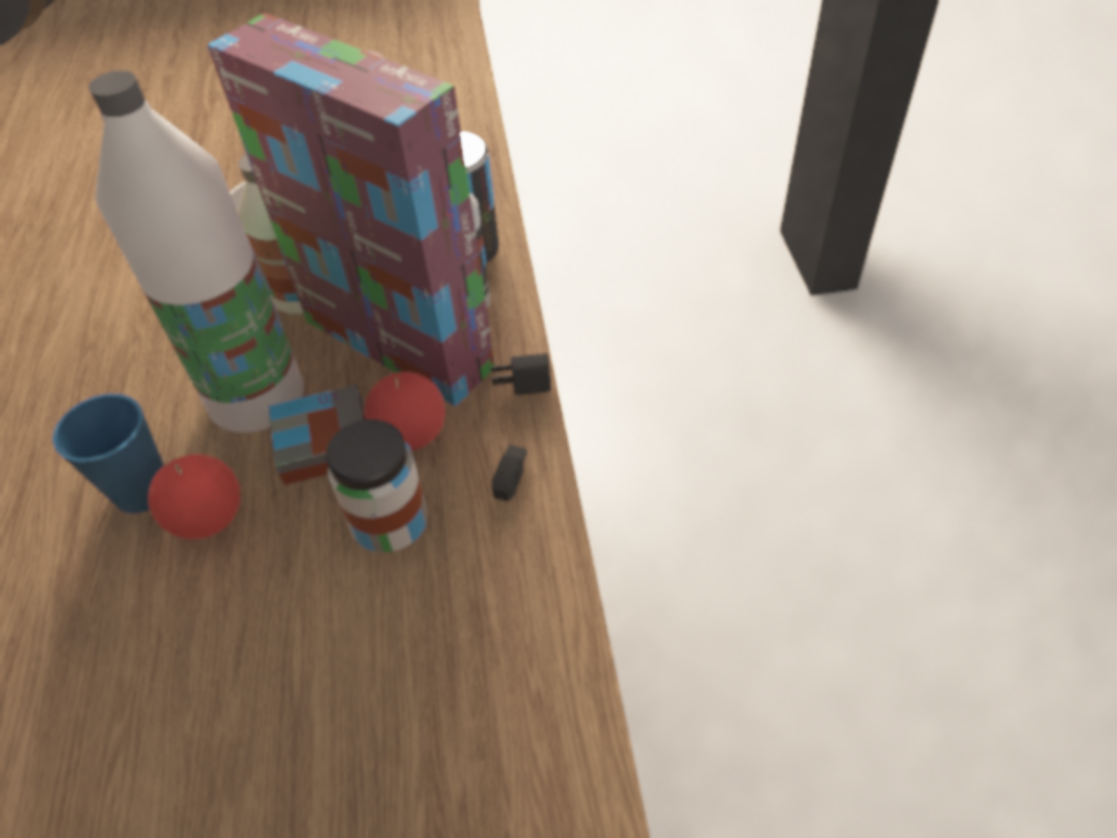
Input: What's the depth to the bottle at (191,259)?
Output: Roughly 658 mm.
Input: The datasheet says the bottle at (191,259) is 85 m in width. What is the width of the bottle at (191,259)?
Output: 85 m can't be right. It looks like about 85 mm.
